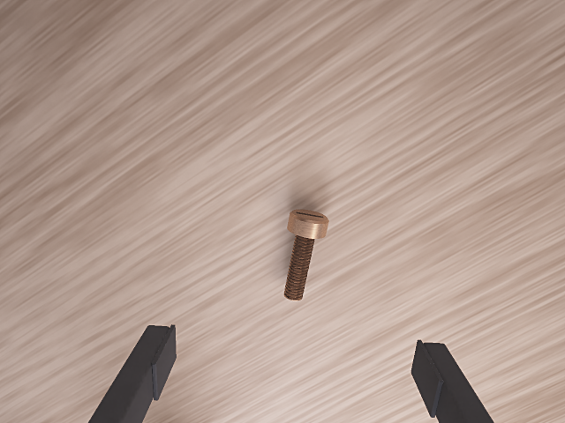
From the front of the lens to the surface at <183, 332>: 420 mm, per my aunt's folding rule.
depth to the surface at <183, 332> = 420 mm
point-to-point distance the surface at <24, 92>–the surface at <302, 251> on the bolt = 306 mm
